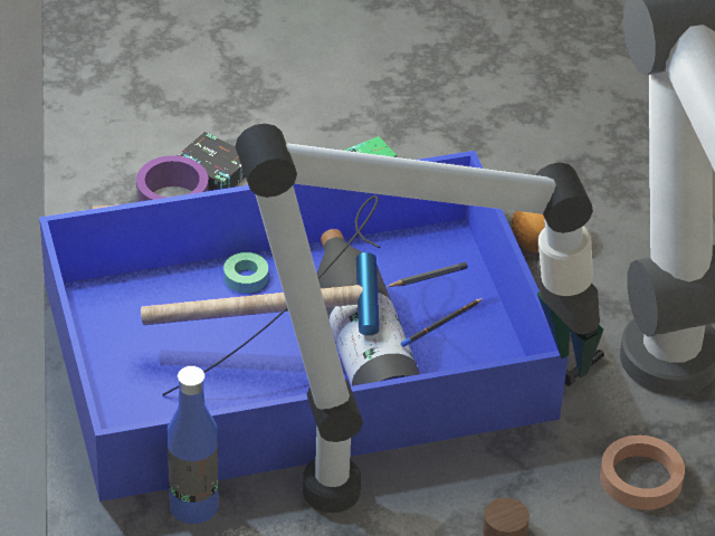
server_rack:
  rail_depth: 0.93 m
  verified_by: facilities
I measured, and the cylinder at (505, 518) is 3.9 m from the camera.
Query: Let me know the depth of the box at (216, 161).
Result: 4.51 m
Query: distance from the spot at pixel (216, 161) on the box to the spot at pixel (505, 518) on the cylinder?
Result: 0.99 m
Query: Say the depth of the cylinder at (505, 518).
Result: 3.9 m
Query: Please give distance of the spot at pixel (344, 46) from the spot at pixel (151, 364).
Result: 0.95 m
